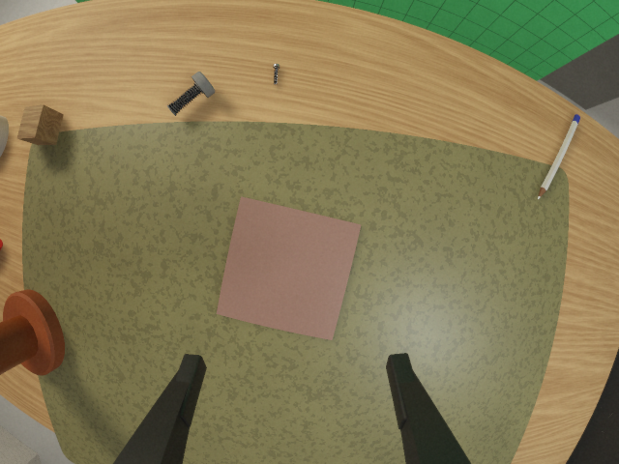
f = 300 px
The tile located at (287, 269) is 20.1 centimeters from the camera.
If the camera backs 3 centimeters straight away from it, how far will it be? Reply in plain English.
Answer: That would be 23.1 centimeters.
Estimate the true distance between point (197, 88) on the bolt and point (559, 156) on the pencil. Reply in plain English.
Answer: Point (197, 88) on the bolt and point (559, 156) on the pencil are 31.2 centimeters apart.
